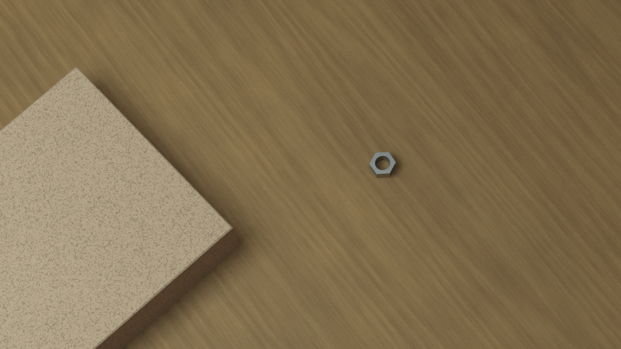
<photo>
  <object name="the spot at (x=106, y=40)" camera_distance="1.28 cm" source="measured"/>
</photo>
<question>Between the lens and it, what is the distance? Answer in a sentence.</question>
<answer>About 1.28 meters, going by the photo. Is 1.28 cm a typo?</answer>
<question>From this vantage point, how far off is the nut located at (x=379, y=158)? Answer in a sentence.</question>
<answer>It's about 1.23 meters away.</answer>
